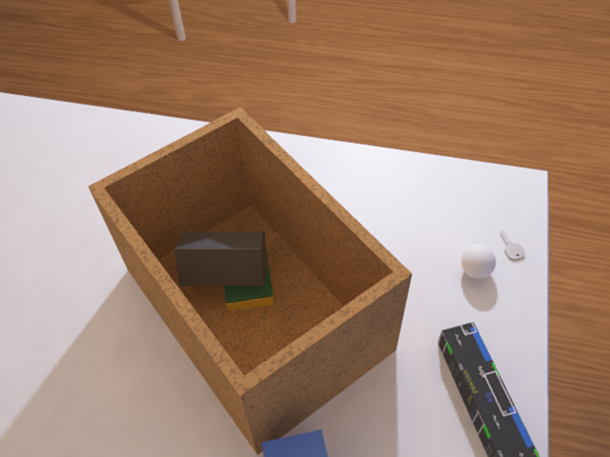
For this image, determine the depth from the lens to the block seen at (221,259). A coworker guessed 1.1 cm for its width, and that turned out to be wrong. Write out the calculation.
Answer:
True size ≈ 6.4 cm
Opposite edges: (221, 232), (221, 286)
Size in the image = 286 - 232 = 54 px
Focal length ≈ 620 px
Depth = focal length * true size / size in the image = 620 * 6.4 / 54 = 73.5 cm
